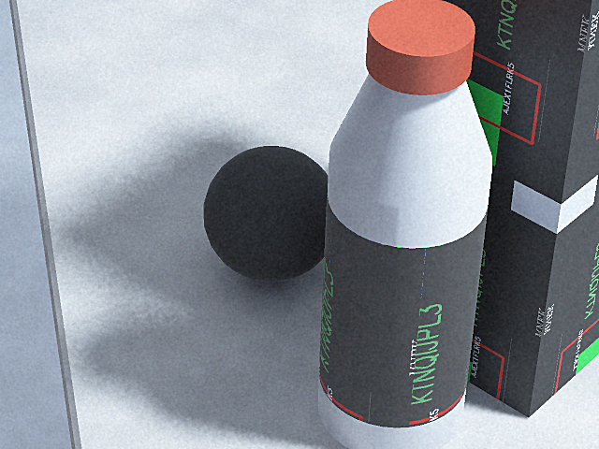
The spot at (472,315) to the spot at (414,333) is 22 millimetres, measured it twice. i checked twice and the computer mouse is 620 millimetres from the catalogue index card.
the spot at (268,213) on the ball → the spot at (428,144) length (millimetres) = 105
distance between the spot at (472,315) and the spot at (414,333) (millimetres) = 22
